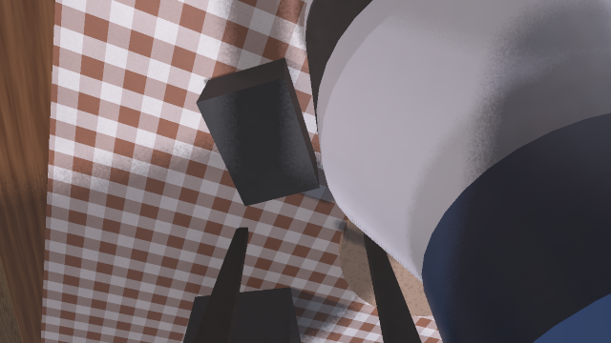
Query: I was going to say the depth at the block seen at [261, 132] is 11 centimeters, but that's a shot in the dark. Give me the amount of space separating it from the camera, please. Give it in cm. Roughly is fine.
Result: 12
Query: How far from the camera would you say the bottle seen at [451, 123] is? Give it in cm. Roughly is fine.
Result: 4
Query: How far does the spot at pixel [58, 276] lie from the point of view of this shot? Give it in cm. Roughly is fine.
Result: 18
